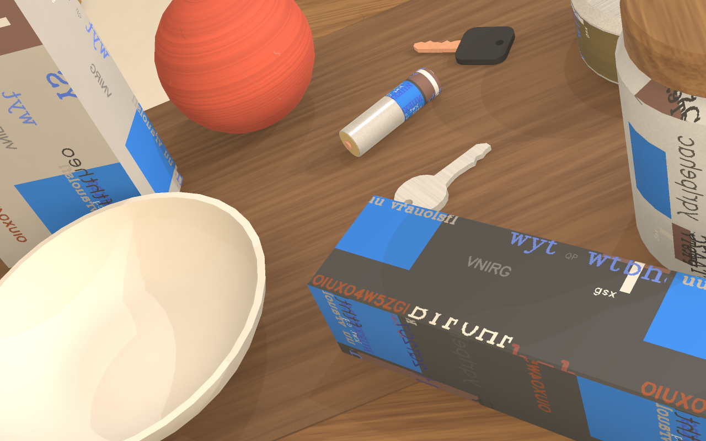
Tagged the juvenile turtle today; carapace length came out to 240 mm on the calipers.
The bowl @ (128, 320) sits 375 mm from the camera.
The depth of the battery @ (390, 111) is 404 mm.
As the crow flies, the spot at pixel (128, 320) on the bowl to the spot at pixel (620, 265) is 200 mm.
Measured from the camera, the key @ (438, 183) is 375 mm away.
